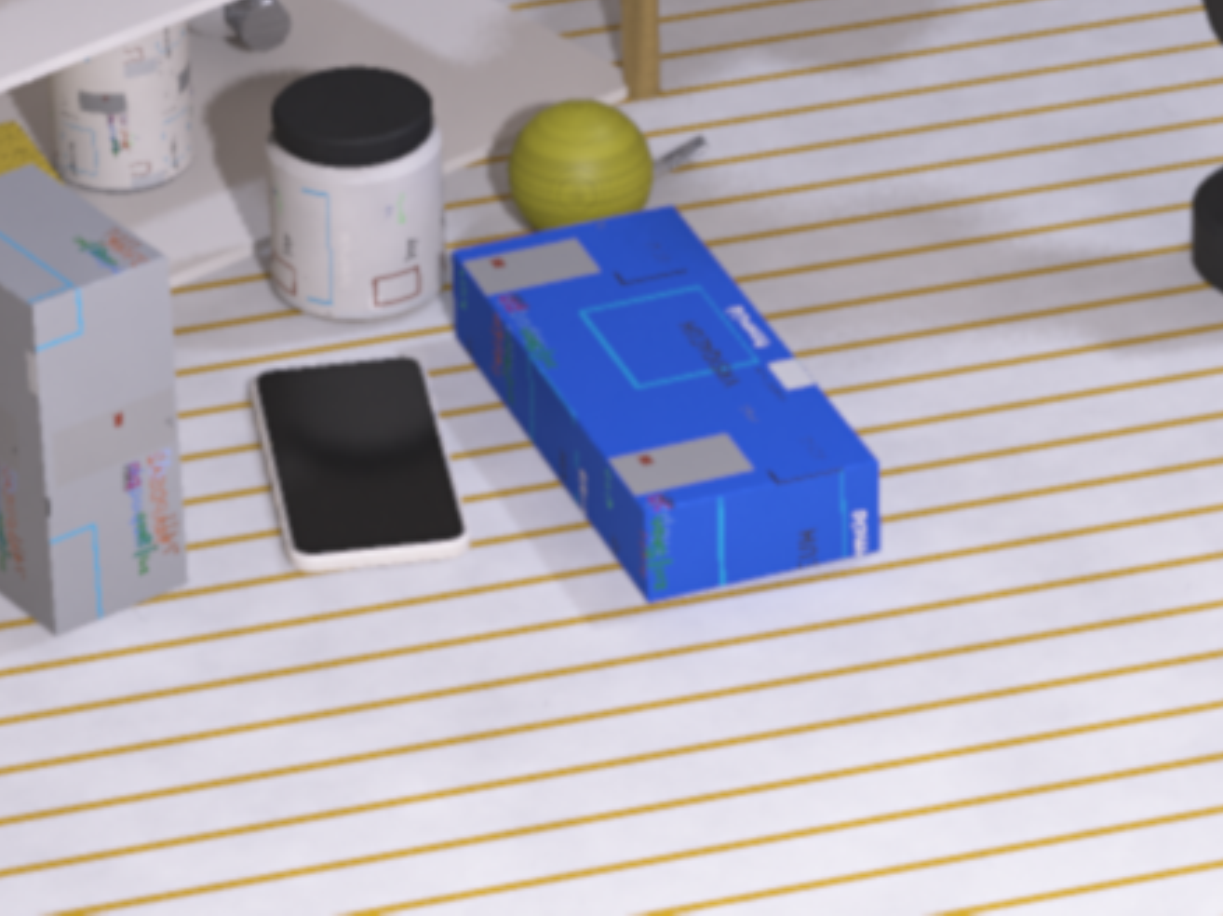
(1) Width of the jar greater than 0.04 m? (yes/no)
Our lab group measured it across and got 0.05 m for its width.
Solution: Yes
